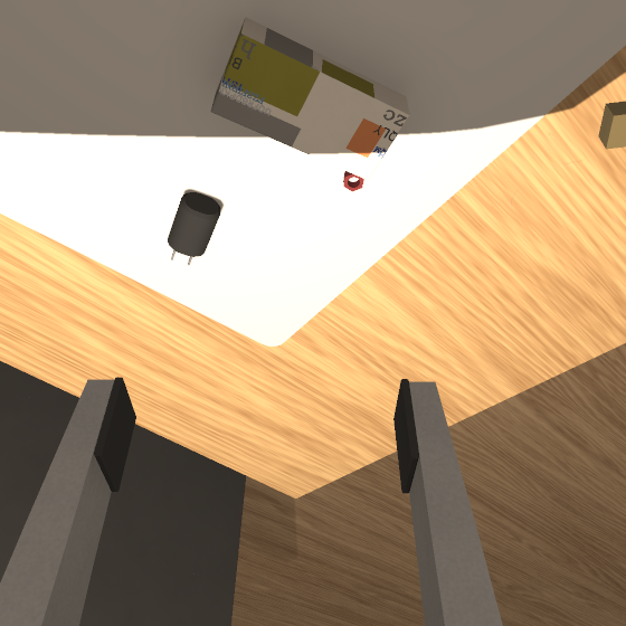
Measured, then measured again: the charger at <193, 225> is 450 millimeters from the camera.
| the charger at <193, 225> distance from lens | 450 millimeters. |
